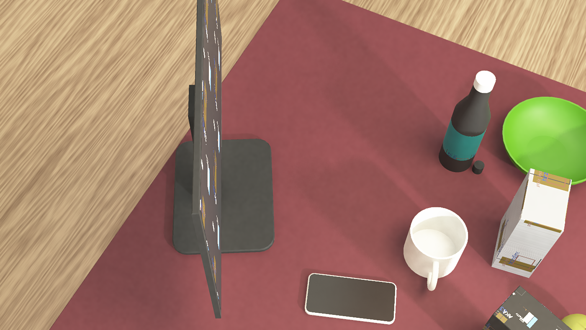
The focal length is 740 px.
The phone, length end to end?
142 mm

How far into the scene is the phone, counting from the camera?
1174 mm

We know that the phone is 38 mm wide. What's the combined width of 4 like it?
152 mm

